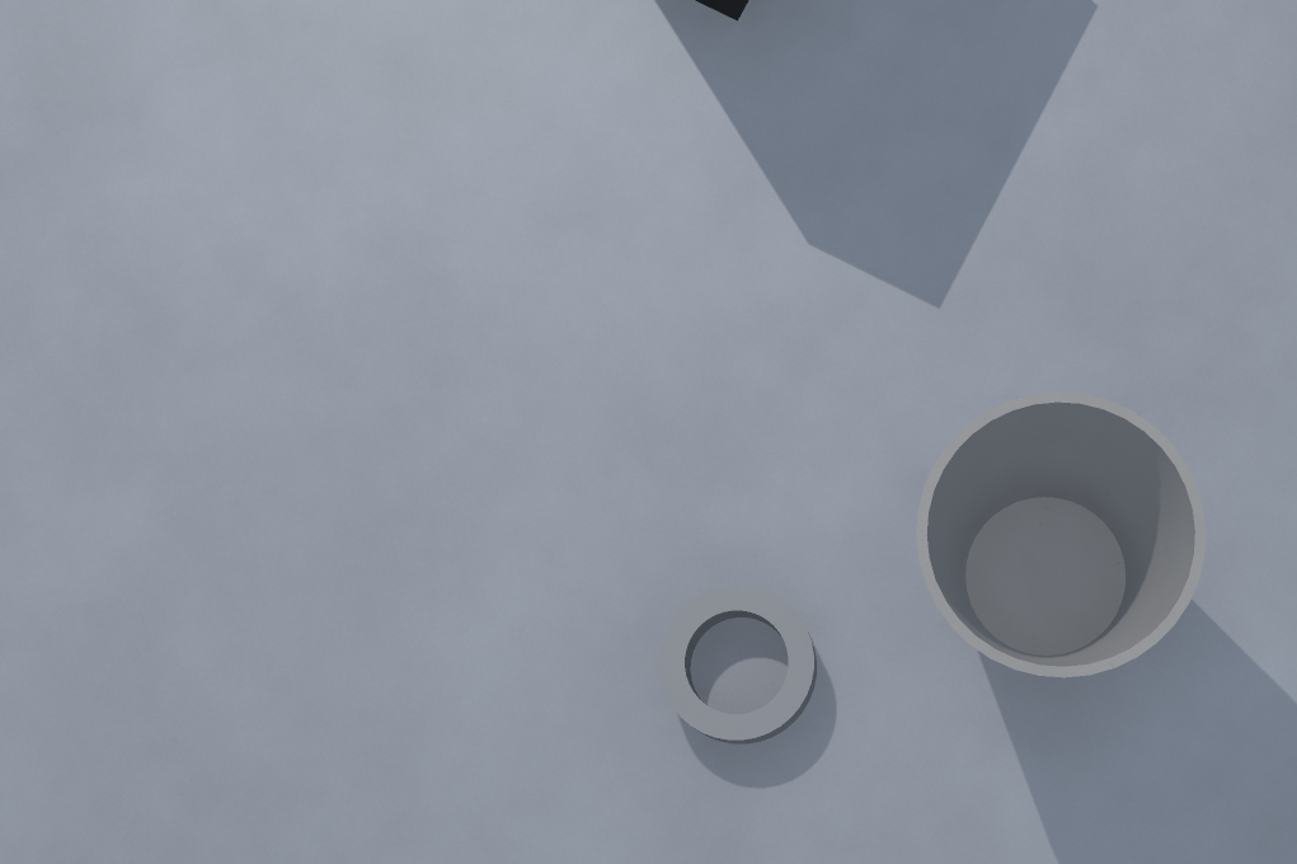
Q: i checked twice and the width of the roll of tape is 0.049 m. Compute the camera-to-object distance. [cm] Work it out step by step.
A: Real span = 4.9 cm (given)
Edges: (682, 608), (794, 720)
Span in pixels = √((794 - 682)² + (720 - 608)²) = 158 px
Focal length ≈ 2470 px
Distance = focal length × real span / span in pixels = 2470 × 4.9 / 158 = 76.6 cm
